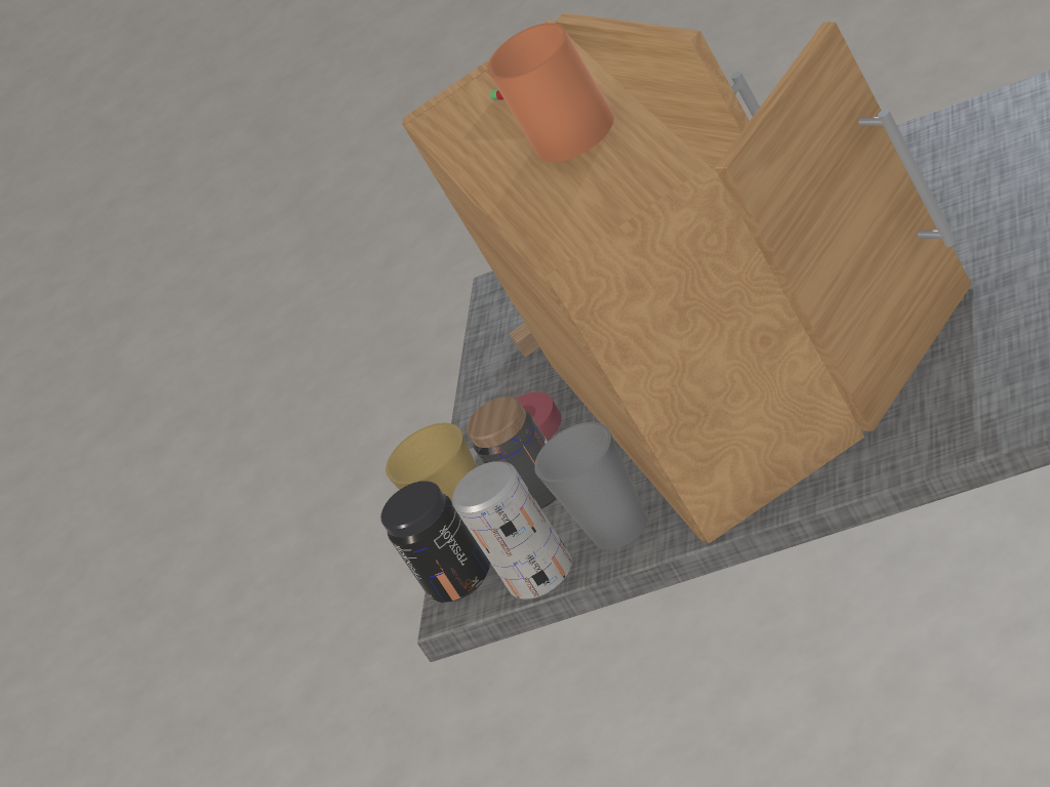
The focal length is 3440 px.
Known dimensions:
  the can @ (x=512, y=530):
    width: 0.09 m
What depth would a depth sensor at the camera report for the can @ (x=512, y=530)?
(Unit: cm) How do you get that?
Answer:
Actual size ≈ 9.0 cm (given)
Edges: (482, 550), (542, 510)
Size in the image = sqrt((542 - 482)^2 + (550 - 510)^2) = 72 px
Distance = focal length * actual size / size in the image = 3440 * 9.0 / 72 = 430.0 cm
